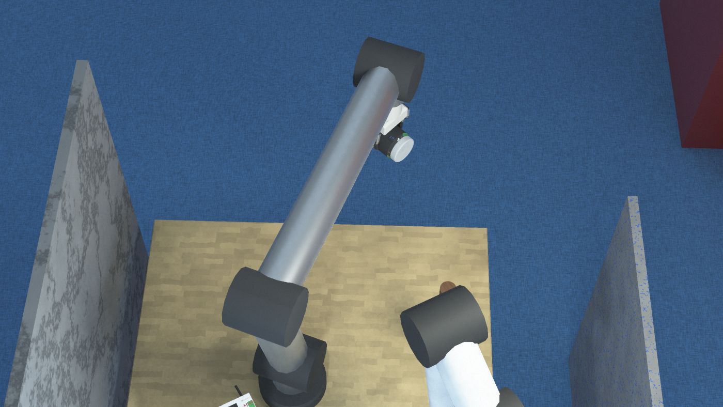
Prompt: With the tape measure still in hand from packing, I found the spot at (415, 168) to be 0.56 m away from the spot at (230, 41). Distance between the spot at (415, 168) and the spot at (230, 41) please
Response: 0.56 m

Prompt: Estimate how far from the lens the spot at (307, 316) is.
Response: 1.73 m

